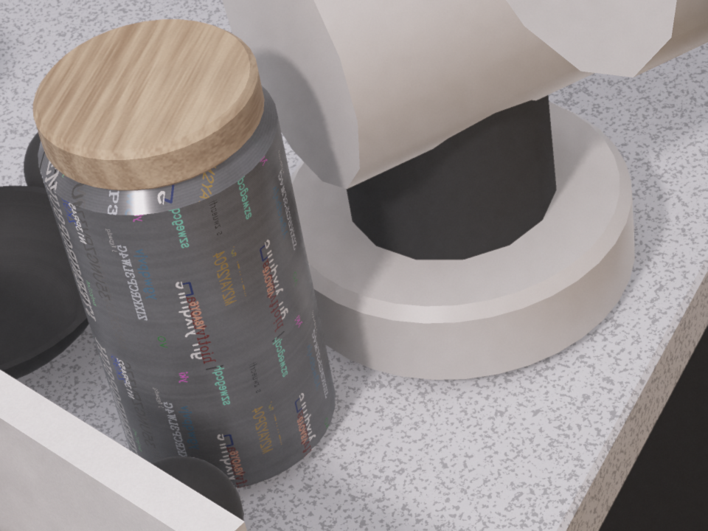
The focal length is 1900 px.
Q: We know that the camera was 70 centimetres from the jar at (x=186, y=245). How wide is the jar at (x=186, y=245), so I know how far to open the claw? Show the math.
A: Distance = 70.0 cm (your figure)
Edge pixels: (78, 290), (298, 219)
Size in pixels = sqrt((298 - 78)^2 + (290 - 219)^2) = 231 px
Actual size = distance * size in pixels / focal length = 70.0 * 231 / 1900 = 8.5 cm
